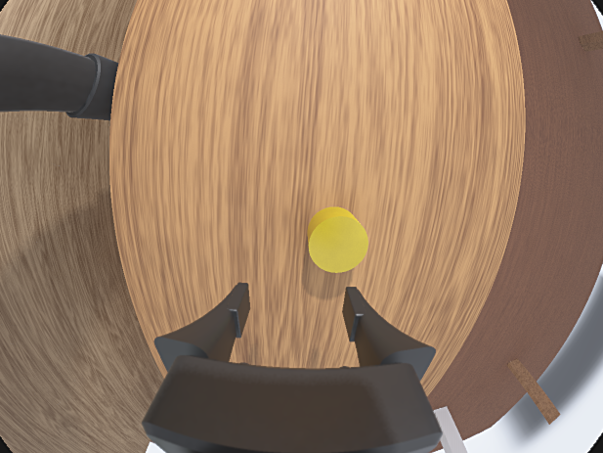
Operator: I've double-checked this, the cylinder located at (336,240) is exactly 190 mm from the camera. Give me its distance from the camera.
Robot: 190 mm
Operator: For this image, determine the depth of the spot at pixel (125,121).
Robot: 187 mm
